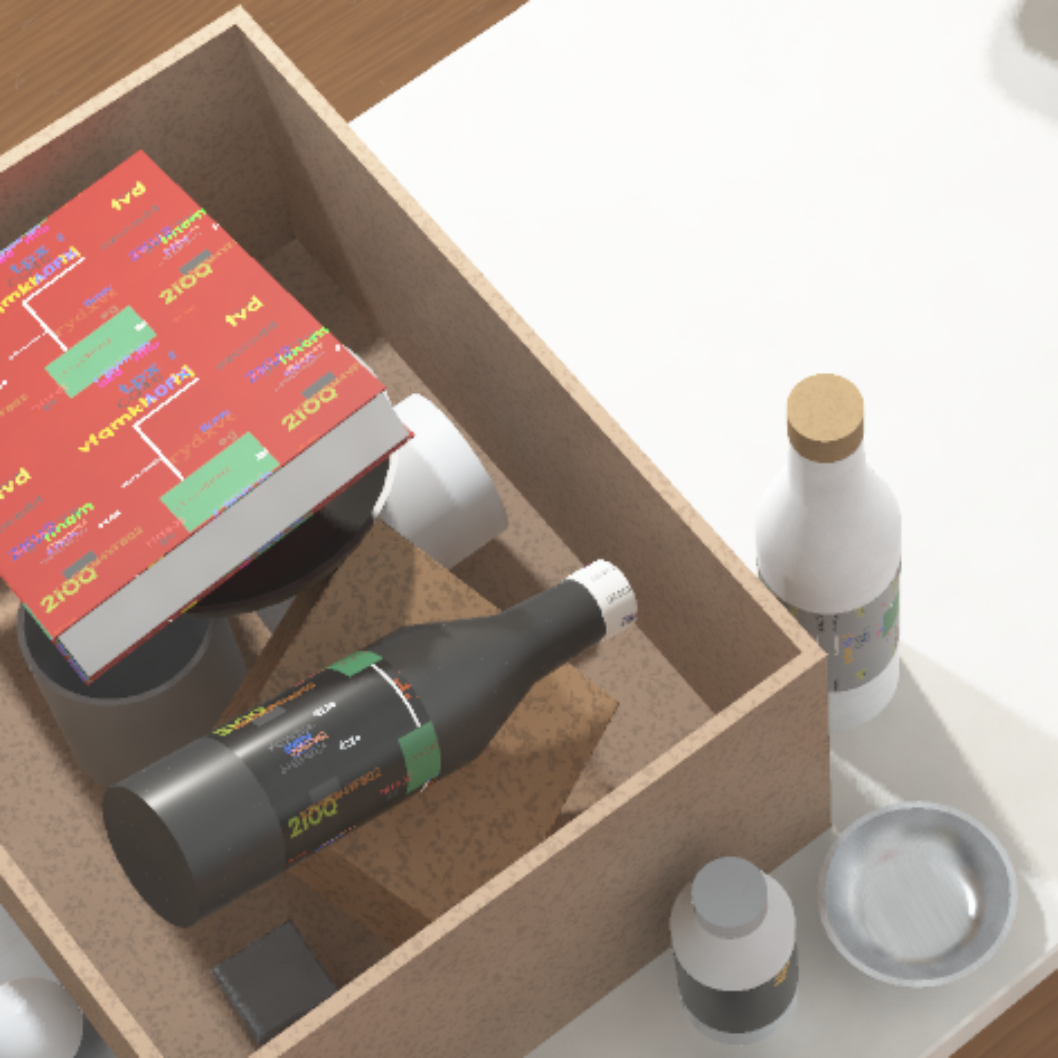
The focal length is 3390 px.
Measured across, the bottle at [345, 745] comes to 0.06 meters.
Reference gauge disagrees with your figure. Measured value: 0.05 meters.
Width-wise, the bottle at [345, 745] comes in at 0.05 meters.
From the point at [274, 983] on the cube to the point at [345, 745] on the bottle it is 0.14 meters.
